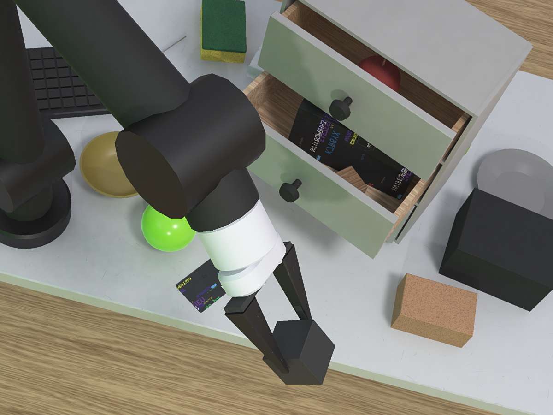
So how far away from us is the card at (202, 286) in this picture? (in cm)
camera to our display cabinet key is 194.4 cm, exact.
Maybe 123.3 cm.
